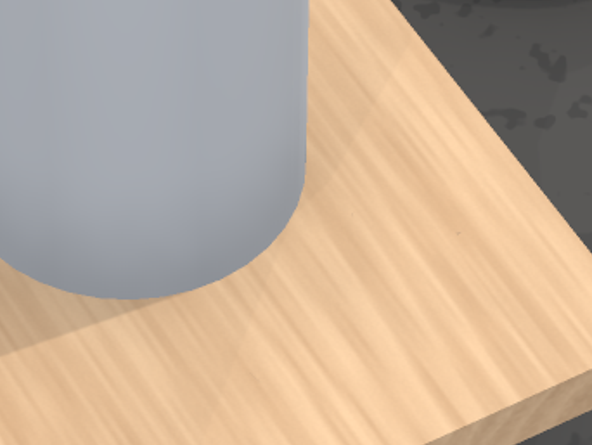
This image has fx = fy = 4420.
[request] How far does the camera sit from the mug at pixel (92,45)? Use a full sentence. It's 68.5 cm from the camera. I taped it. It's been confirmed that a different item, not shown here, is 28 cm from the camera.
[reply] The mug at pixel (92,45) is at a depth of 68.5 cm.
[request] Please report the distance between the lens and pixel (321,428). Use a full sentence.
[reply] The camera depth at pixel (321,428) is 71.5 cm.
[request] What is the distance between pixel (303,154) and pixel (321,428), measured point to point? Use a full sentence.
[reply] Taking depth into account, pixel (303,154) and pixel (321,428) are 5.2 cm apart.
